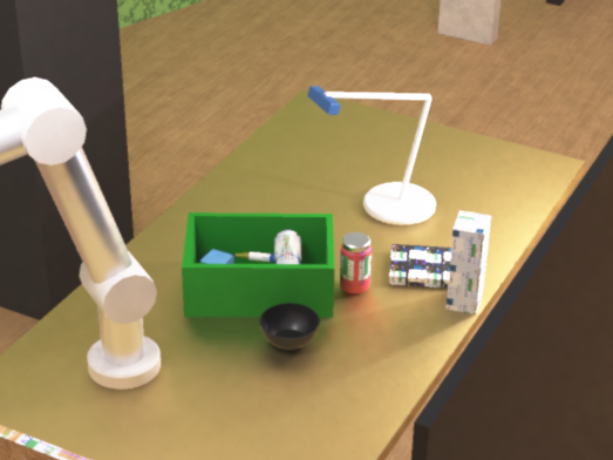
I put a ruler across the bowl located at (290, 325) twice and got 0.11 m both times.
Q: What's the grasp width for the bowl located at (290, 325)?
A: 0.11 m
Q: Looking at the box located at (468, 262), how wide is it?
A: 0.07 m
